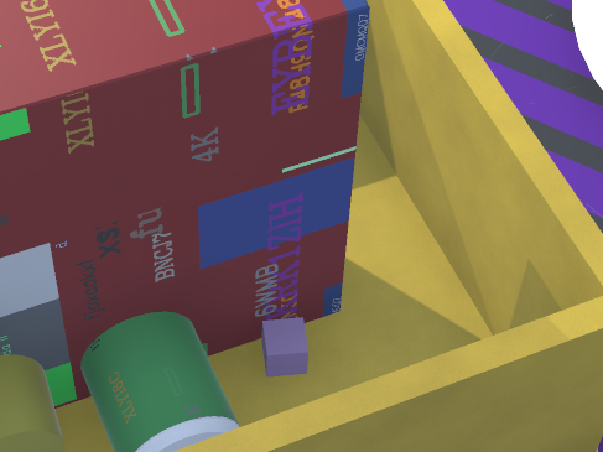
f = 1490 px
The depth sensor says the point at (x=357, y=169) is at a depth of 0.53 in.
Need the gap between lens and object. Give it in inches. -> Roughly 29.9 in. The 0.53 in figure must have the wrong number or unit.
